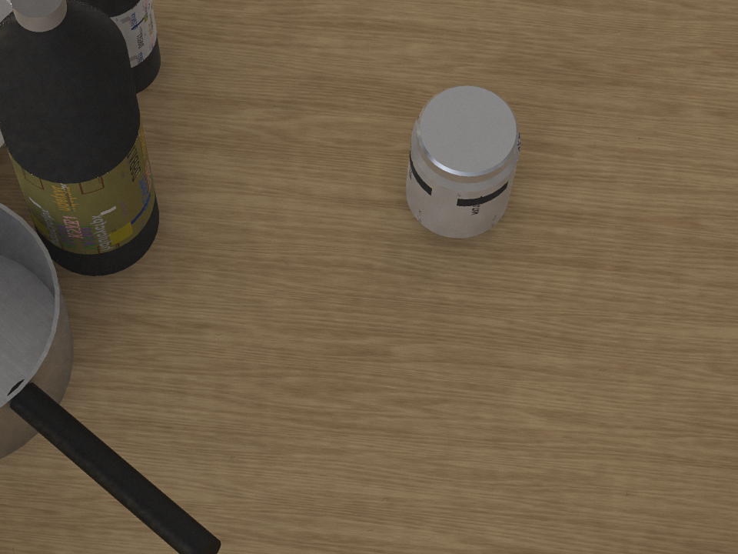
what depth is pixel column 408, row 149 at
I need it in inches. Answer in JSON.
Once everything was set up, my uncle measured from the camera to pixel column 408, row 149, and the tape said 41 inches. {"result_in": 41}
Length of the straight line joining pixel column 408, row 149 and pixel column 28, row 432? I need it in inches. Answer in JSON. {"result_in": 10.5}
